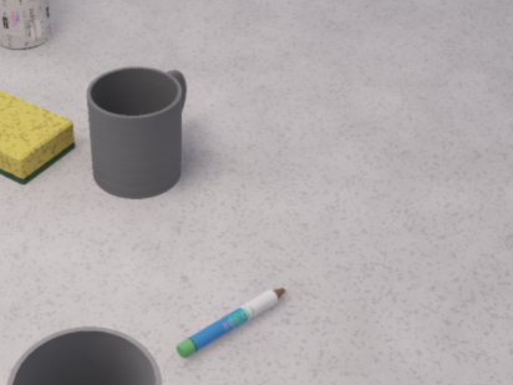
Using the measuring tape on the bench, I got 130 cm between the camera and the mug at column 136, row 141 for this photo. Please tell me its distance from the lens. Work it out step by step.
Distance from the camera ≈ 130.0 cm, as given
There's nothing to calculate: the depth is 130.0 cm.
